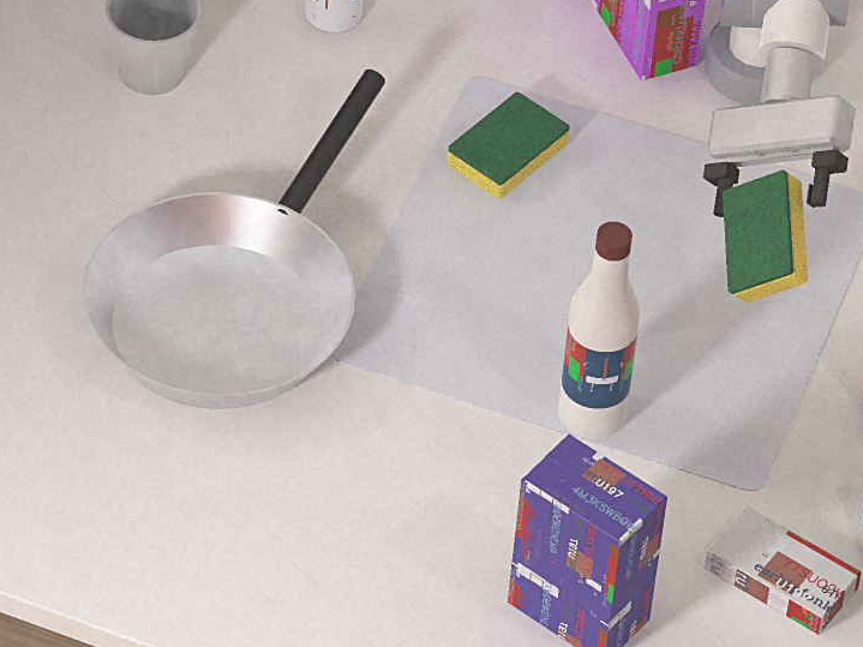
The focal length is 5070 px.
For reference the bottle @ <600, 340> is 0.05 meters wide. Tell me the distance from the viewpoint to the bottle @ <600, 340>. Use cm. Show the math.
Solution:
True size = 5.0 cm (your figure)
Edge pixels: (567, 325), (637, 334)
Size in the image = sqrt((637 - 567)^2 + (334 - 325)^2) = 71 px
Distance = focal length * true size / size in the image = 5070 * 5.0 / 71 = 357.0 cm
